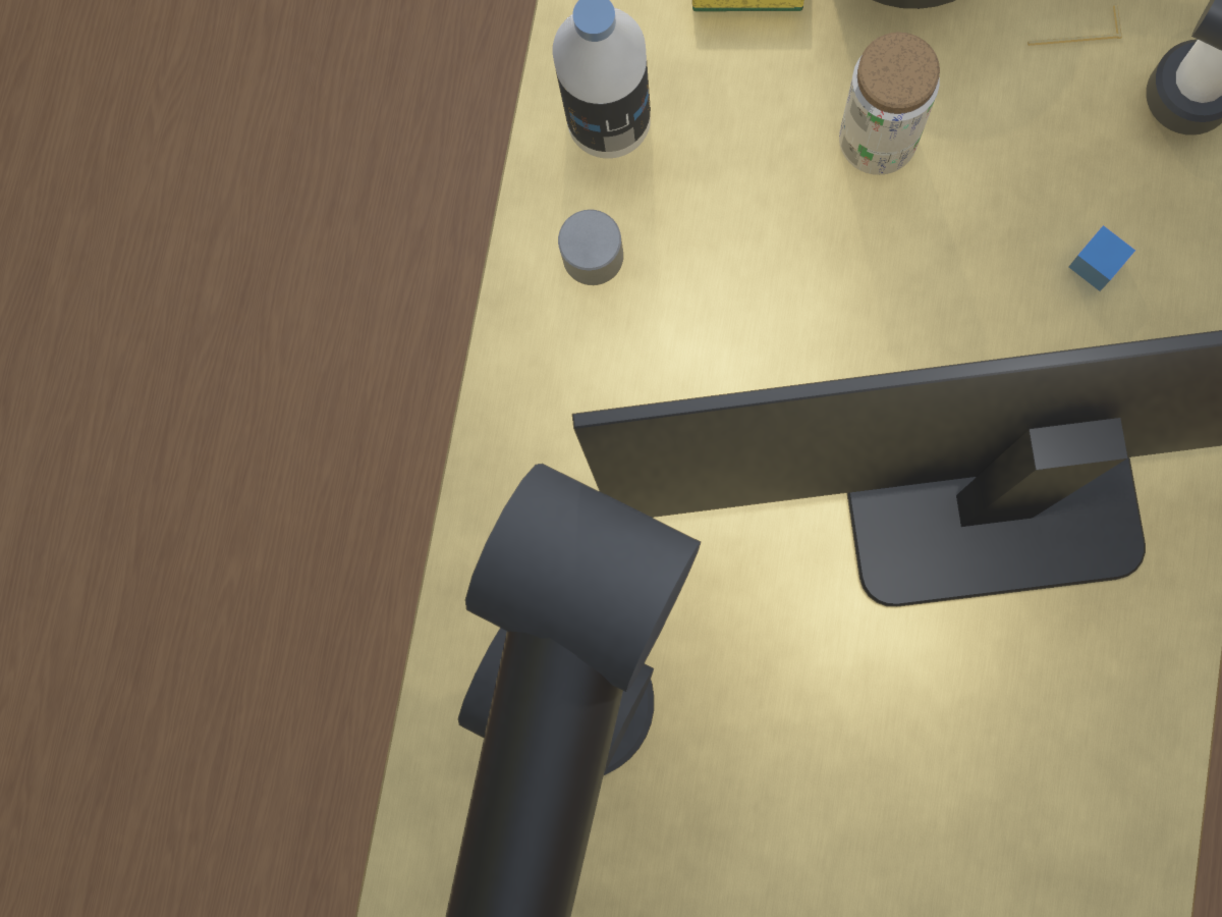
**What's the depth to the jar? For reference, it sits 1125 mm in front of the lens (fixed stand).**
The jar has a depth from the camera of 1125 mm.

